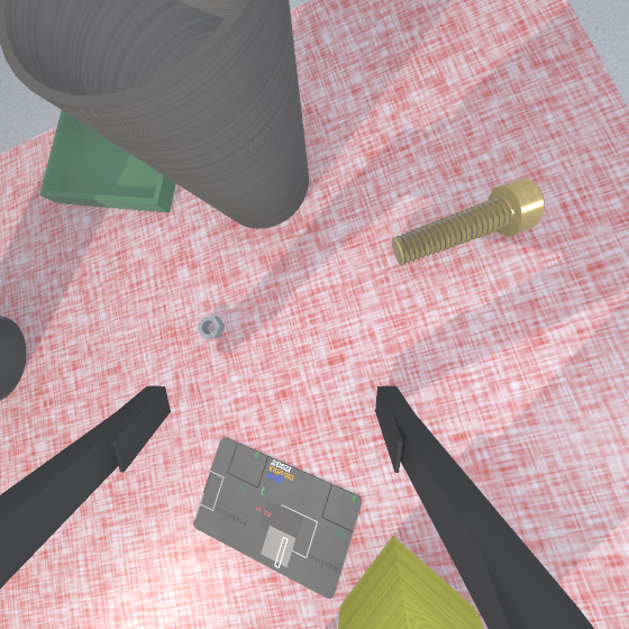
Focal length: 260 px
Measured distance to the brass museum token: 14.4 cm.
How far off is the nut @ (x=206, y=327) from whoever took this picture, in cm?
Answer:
around 16.3 cm
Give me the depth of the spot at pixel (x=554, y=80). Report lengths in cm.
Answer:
around 14.5 cm
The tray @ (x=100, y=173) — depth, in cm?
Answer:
around 19 cm
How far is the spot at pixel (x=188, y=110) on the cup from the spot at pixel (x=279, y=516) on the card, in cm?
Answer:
around 18.2 cm
